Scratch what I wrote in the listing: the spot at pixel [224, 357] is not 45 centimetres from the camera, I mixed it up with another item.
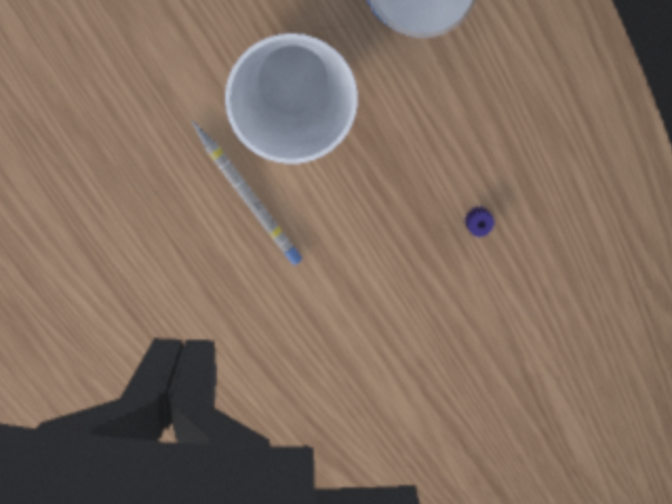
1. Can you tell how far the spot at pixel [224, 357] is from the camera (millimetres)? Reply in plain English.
Measured from the camera, the spot at pixel [224, 357] is 573 mm away.
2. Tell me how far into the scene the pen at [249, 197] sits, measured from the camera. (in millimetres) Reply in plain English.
The distance from the camera to the pen at [249, 197] is 495 mm.
